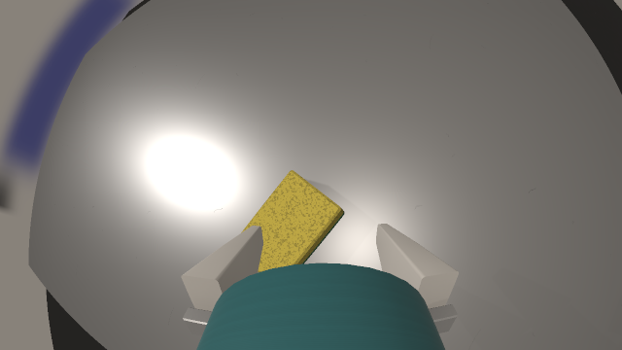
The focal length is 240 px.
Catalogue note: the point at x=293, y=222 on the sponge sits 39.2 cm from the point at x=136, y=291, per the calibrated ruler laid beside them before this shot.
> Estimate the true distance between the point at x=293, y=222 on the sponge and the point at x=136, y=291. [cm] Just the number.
39.2
